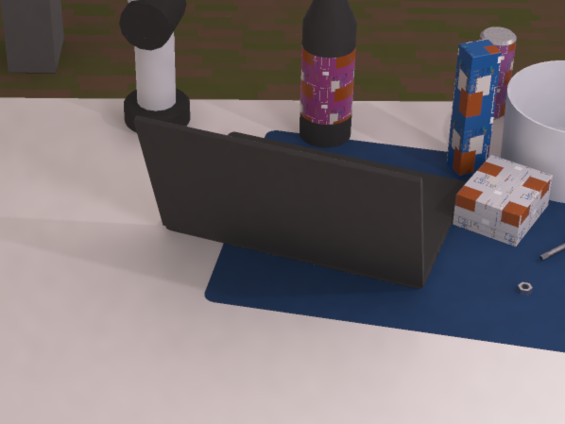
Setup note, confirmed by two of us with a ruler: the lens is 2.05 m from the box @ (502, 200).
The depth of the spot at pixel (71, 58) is 4.46 m.
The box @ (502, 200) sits 2.05 m from the camera.
